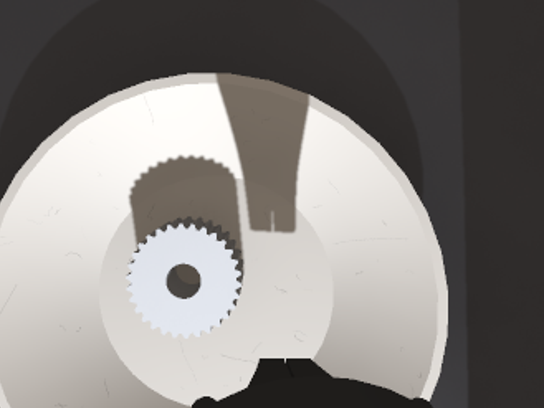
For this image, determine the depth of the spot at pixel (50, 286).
17.8 centimeters
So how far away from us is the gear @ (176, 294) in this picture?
17 centimeters
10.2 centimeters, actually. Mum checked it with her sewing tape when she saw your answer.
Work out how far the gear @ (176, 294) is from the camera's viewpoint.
10.2 centimeters
